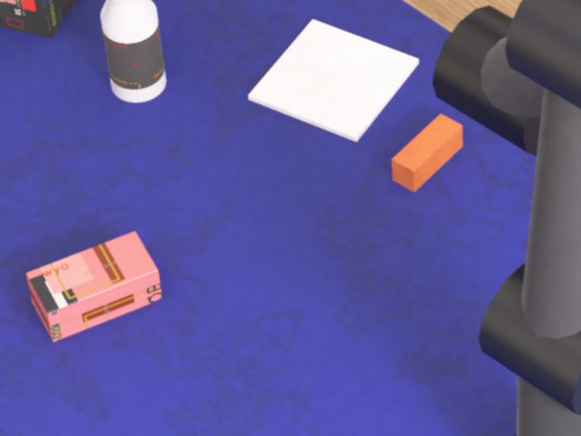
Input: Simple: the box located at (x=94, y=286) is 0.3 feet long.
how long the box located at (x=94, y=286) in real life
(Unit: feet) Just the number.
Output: 0.3
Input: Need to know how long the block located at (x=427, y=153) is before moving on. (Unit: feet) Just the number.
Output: 0.2
